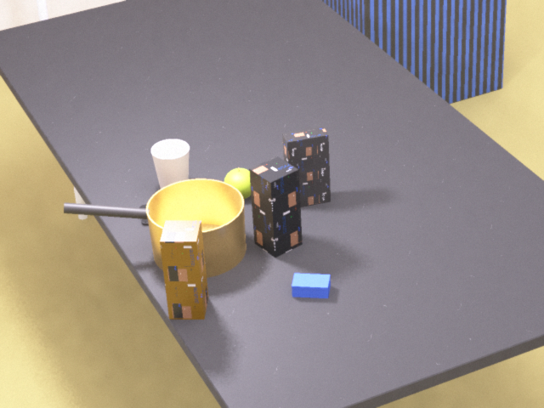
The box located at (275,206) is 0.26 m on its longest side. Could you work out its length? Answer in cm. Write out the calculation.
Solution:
Actual span = 26.0 cm, as given
No estimate is needed, so the answer is 26.0 cm.
